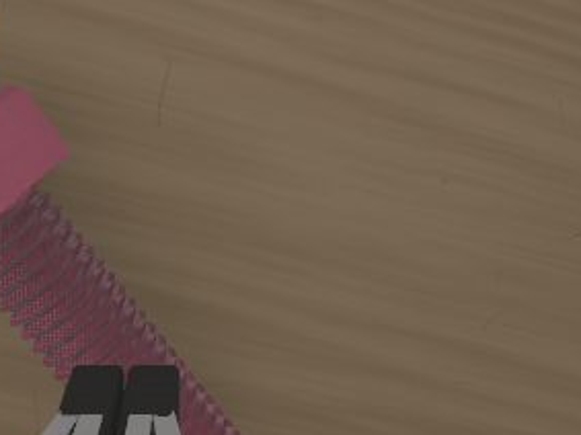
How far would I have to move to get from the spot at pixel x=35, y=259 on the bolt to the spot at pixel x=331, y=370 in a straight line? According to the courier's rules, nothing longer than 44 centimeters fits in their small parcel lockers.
~6.9 centimeters.
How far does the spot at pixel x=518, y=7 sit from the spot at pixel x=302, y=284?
~6.7 centimeters.
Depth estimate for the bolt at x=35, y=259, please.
~11.6 centimeters.
